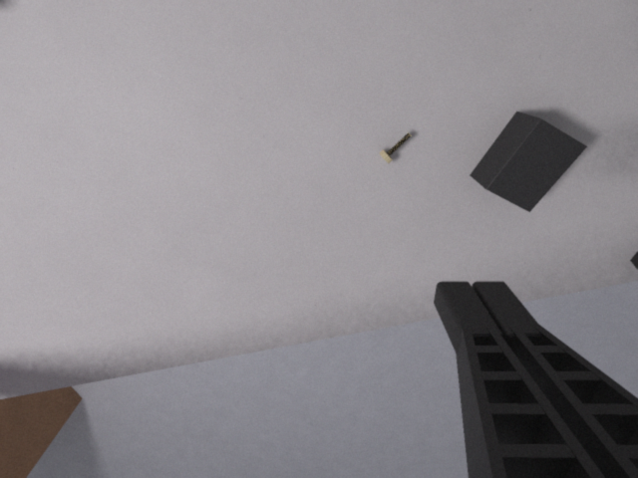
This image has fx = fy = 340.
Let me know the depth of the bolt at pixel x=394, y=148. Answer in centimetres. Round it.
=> 22
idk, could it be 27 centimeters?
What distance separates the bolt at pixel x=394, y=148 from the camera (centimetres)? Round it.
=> 22
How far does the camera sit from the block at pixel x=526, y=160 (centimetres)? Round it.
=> 20
